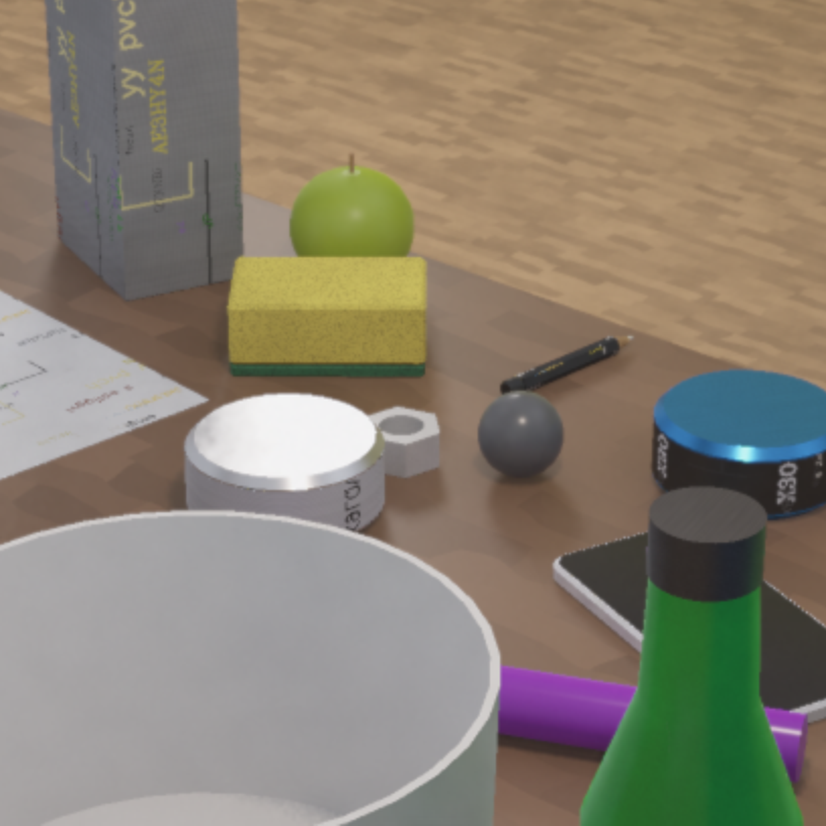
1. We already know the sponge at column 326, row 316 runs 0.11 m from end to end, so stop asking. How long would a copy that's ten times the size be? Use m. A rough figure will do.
1.1 m
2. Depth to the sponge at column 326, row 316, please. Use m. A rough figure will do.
around 1.57 m
